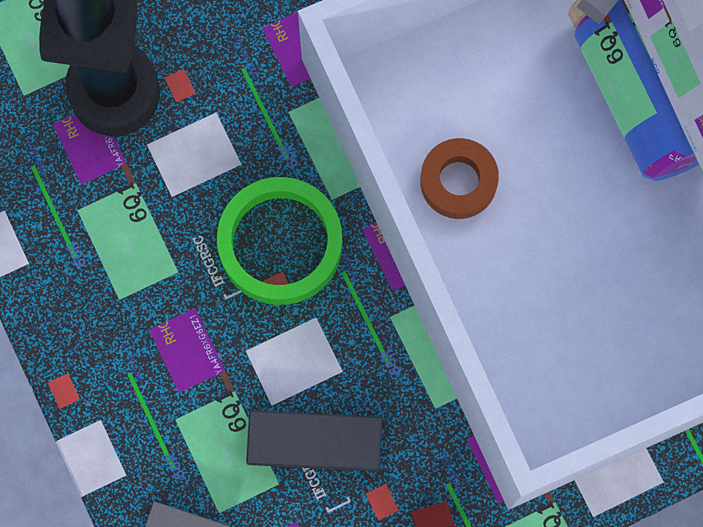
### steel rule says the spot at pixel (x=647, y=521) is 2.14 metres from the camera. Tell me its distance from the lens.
2.14 metres

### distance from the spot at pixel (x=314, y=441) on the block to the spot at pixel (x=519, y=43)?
~0.36 metres

